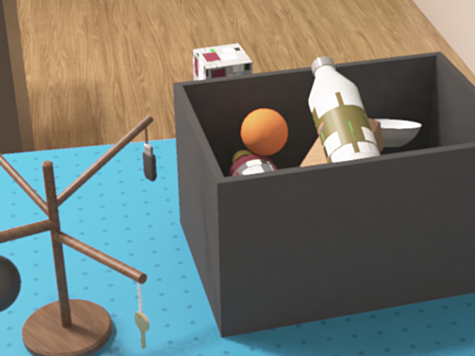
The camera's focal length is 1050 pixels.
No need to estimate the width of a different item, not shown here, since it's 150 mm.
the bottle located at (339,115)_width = 62 mm
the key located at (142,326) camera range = 1119 mm
